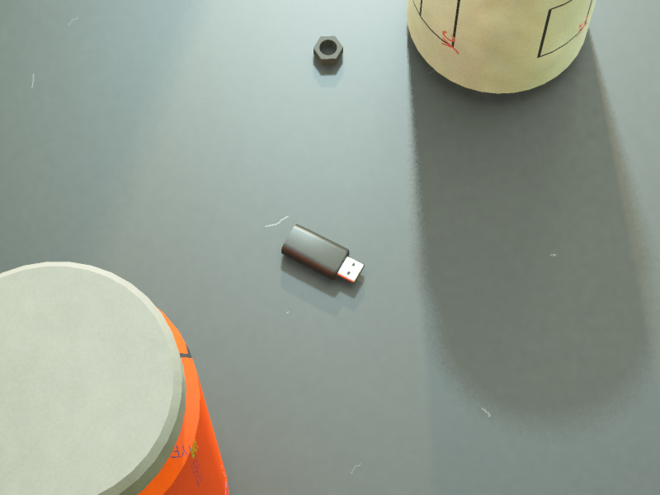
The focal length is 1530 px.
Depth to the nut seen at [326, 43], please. 0.575 metres.
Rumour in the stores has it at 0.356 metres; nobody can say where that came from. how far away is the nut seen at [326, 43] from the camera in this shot 0.575 metres.
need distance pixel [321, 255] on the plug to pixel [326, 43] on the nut 0.088 metres.
